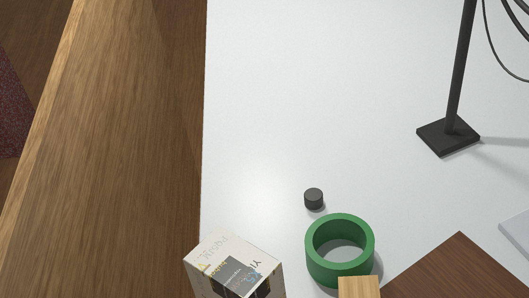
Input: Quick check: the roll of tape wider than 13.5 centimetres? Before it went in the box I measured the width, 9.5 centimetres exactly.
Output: No
